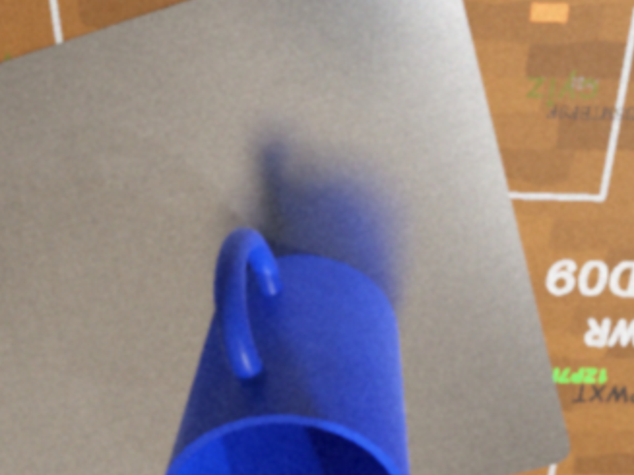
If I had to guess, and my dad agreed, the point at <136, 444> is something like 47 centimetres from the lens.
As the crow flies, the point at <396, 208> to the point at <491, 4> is 9 centimetres.
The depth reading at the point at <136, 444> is 39 centimetres.
